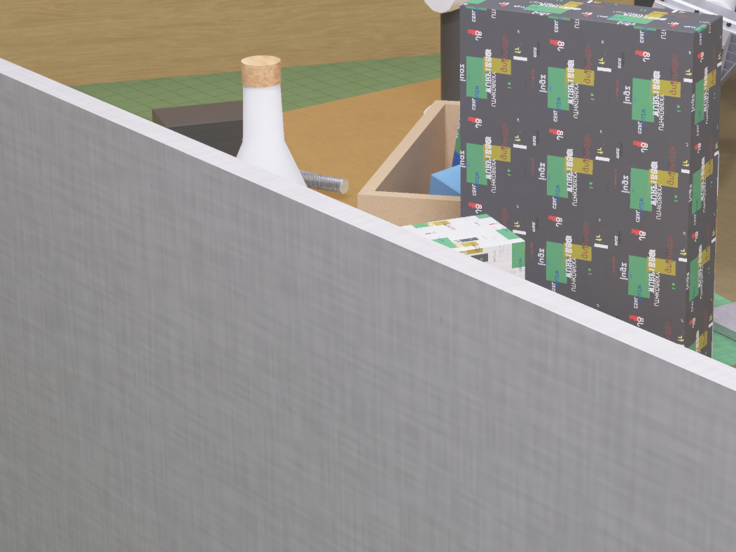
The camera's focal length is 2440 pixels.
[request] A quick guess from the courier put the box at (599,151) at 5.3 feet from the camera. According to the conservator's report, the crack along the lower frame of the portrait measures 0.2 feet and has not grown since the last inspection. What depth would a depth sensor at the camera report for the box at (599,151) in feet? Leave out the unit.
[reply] 6.3
